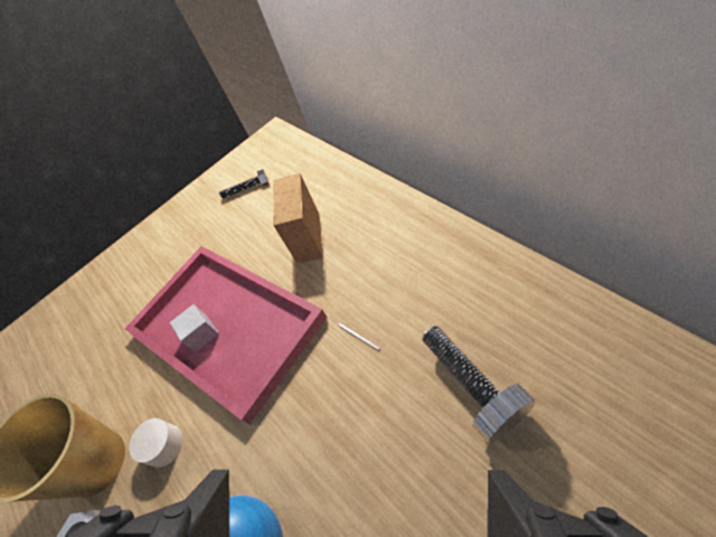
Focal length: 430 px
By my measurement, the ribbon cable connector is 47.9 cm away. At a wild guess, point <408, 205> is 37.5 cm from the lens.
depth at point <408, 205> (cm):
49.3
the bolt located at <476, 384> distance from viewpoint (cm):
33.2
